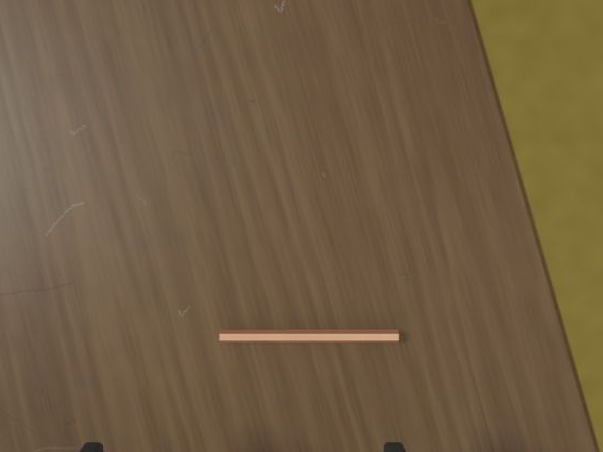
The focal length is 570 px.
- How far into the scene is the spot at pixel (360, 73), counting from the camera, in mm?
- 175 mm.
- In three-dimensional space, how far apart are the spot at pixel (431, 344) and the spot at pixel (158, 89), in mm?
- 115 mm.
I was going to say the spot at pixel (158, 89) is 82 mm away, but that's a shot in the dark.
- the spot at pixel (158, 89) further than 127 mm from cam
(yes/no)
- Yes.
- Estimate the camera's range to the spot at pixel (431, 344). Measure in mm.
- 173 mm.
